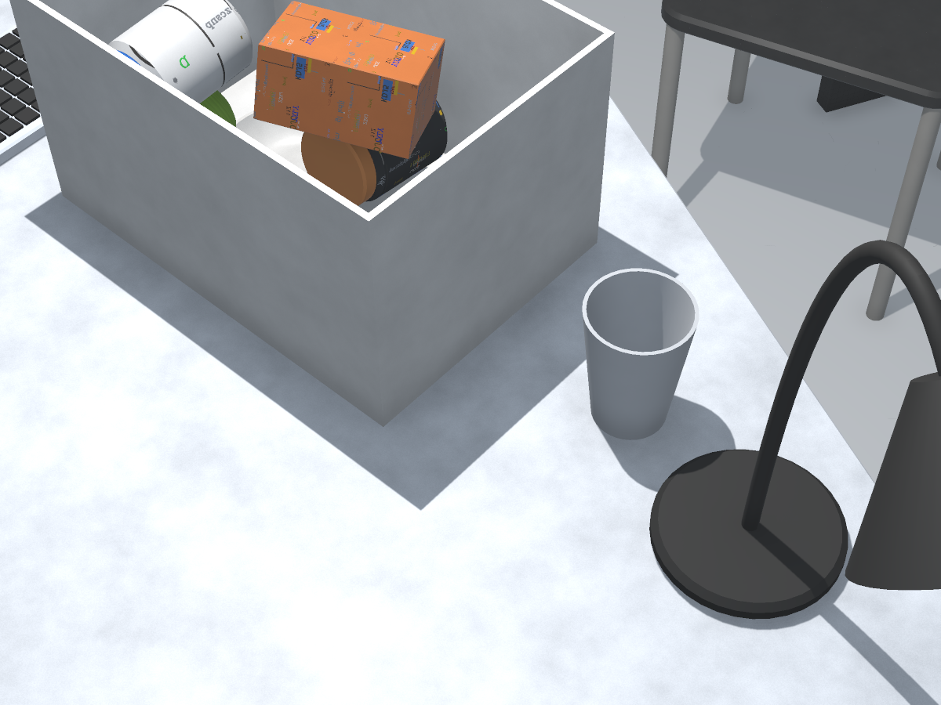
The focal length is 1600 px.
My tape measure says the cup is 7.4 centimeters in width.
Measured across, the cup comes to 7.4 centimeters.
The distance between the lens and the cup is 119.2 centimeters.
